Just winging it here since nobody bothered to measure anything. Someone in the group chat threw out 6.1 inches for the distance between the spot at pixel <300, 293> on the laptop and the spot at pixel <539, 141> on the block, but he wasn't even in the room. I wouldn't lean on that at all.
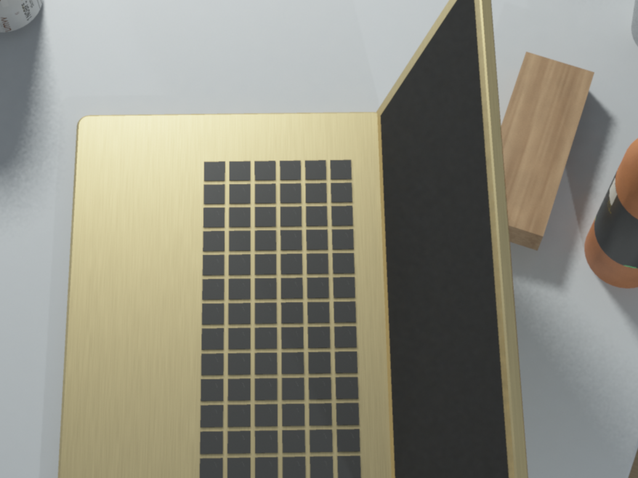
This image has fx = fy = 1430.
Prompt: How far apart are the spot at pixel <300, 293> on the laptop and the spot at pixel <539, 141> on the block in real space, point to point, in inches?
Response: 8.4 inches

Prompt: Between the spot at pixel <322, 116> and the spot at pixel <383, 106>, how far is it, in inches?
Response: 1.9 inches

